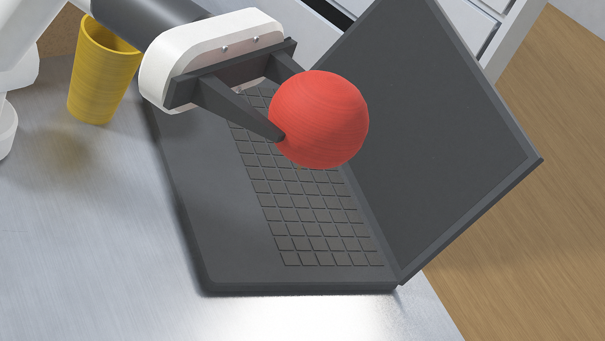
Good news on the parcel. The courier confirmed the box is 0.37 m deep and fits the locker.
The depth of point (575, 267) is 2.52 m.
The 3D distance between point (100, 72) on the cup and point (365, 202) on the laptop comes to 0.3 m.
